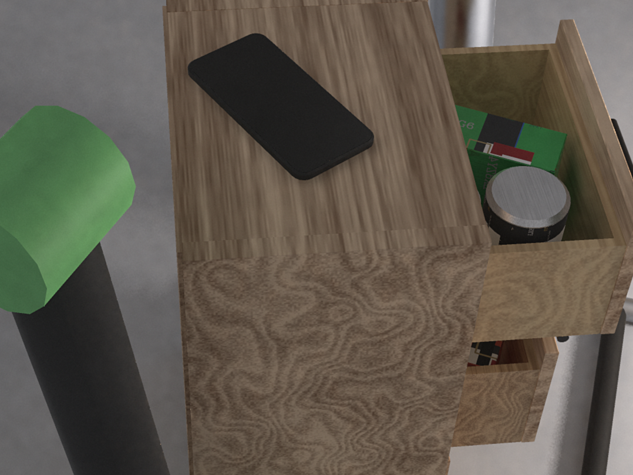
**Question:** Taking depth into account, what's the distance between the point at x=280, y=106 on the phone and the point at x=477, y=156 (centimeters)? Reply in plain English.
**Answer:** Just about 17.9 centimeters.

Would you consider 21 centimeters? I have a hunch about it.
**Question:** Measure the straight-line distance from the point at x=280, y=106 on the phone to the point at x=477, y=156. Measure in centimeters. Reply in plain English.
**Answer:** 17.9 centimeters

